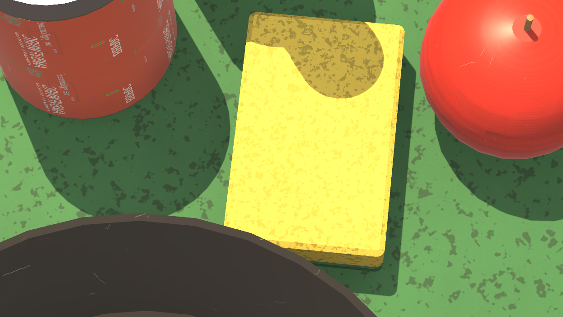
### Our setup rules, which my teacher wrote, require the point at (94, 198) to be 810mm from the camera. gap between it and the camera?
711mm

